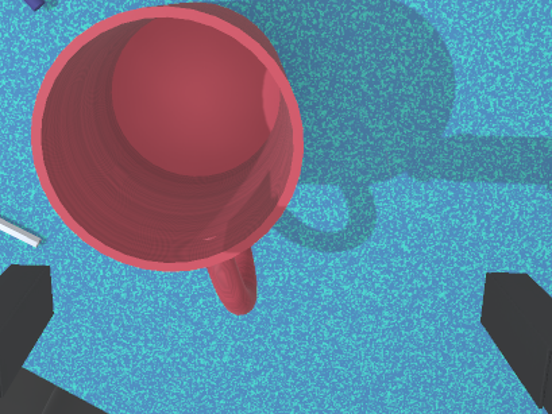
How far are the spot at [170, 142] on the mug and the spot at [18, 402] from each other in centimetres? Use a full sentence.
The segment joining the spot at [170, 142] on the mug and the spot at [18, 402] has a length of 41.3 cm.
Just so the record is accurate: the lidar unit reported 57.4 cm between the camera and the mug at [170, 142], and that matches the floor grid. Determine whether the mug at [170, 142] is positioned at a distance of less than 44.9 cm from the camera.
no
